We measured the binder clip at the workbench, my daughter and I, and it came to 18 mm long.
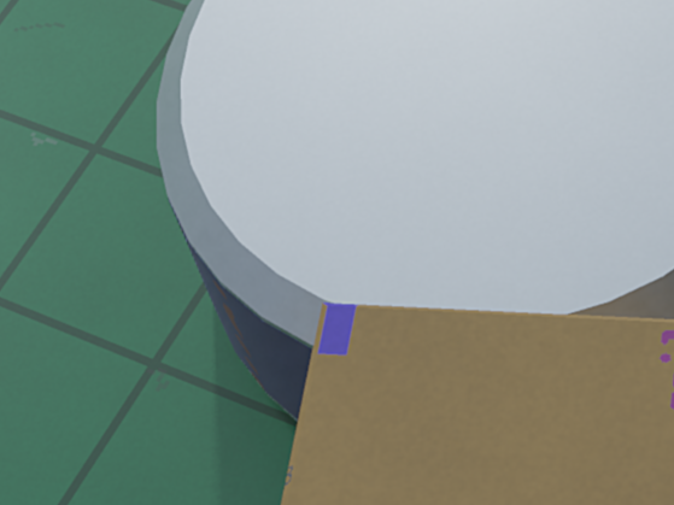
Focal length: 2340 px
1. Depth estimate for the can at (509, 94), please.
278 mm
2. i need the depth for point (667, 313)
260 mm
